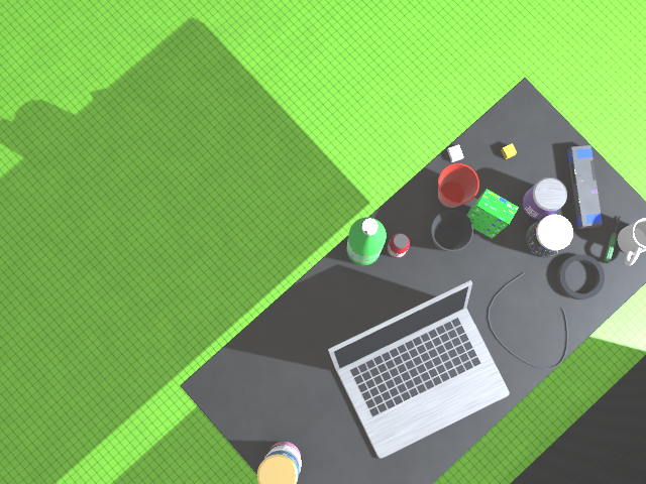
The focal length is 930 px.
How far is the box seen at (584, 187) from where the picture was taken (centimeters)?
205
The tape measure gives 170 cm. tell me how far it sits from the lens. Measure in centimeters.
170
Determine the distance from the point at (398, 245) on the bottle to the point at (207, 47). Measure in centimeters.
115
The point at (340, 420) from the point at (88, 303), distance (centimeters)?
101
